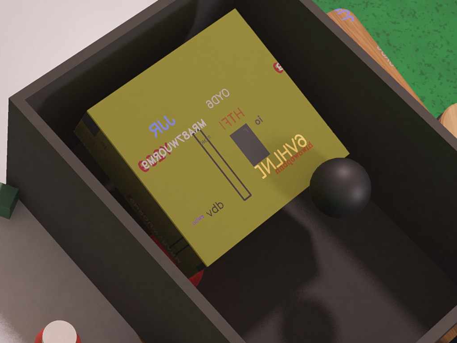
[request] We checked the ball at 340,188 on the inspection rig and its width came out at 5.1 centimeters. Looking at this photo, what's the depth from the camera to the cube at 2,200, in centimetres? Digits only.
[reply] 105
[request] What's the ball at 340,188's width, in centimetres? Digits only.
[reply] 5.1
